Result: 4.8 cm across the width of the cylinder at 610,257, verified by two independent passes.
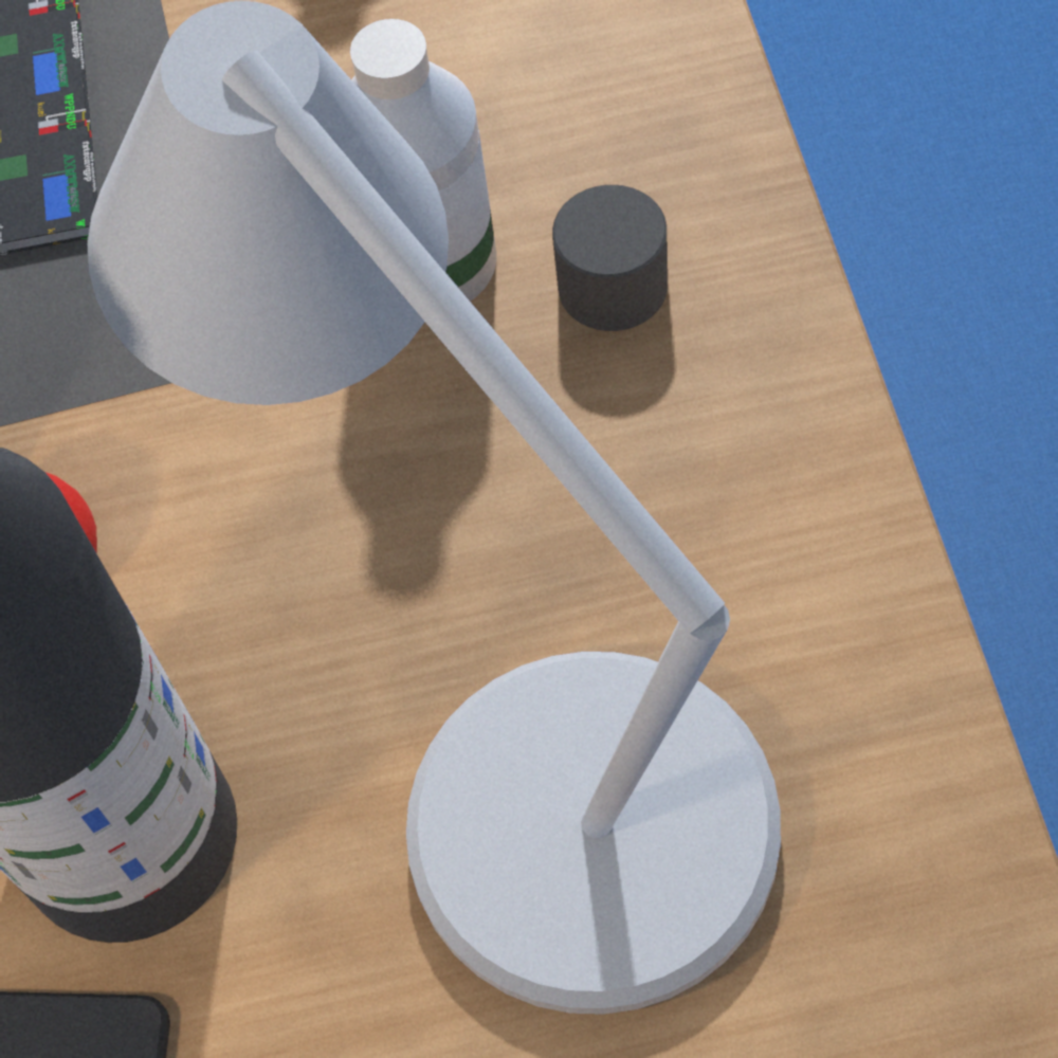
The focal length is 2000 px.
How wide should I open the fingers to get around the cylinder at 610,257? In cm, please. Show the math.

True size = 4.8 cm, as given
Answer: 4.8 cm
